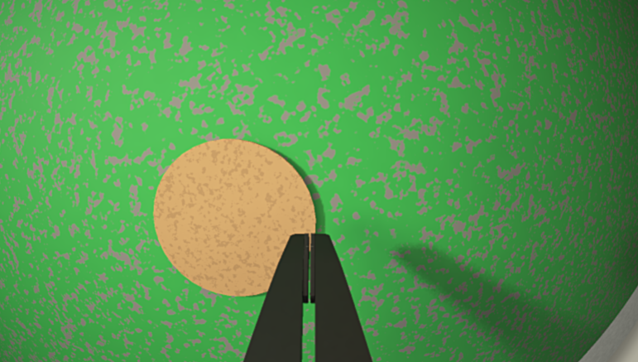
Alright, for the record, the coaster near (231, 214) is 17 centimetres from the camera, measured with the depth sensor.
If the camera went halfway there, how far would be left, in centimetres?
8.5
